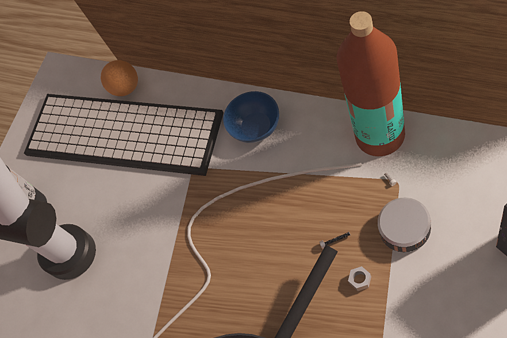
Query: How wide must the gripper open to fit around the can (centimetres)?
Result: 8.4 cm
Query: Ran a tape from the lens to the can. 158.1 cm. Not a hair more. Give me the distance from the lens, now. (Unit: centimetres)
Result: 158.1 cm
